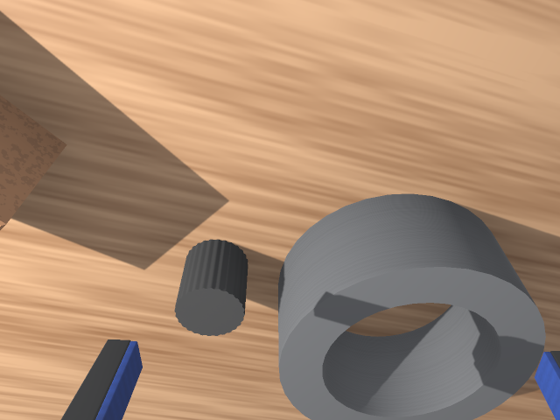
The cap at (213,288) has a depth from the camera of 196 mm.
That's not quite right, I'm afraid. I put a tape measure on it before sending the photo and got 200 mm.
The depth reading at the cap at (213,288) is 200 mm.
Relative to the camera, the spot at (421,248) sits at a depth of 181 mm.
